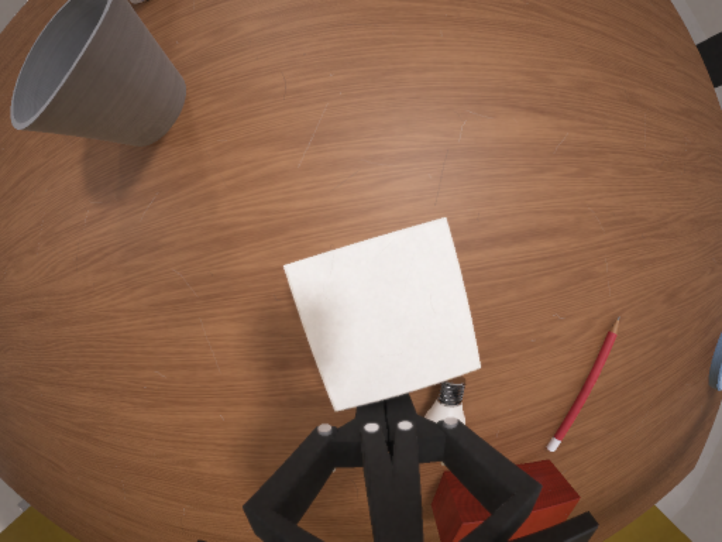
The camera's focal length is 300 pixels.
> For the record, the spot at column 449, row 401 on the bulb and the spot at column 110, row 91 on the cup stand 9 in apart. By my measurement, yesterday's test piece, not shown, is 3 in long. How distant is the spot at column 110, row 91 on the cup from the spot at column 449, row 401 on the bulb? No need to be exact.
Based on your figure, 9 in.
